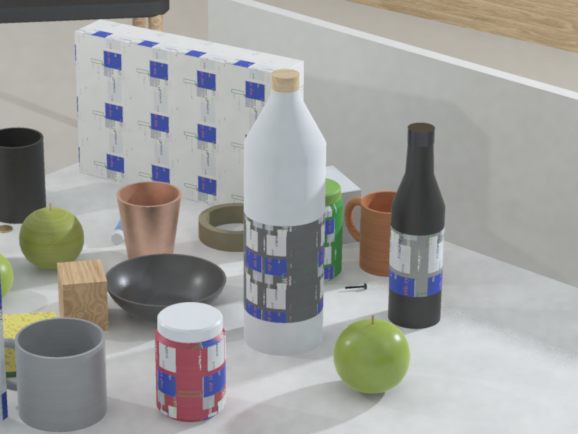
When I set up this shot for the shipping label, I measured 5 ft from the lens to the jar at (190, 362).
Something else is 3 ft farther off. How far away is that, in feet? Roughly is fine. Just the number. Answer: 8
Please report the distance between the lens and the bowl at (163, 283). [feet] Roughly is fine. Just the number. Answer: 6
